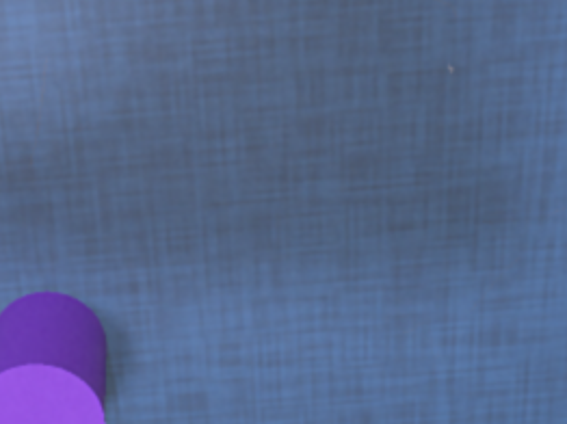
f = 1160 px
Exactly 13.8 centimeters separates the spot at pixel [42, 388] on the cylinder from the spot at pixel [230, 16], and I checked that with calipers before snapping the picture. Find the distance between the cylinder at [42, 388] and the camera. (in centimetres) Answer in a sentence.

The cylinder at [42, 388] has a depth from the camera of 36.2 centimeters.

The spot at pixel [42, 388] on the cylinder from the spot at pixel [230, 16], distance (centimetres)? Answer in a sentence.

The segment joining the spot at pixel [42, 388] on the cylinder and the spot at pixel [230, 16] has a length of 13.8 centimeters.

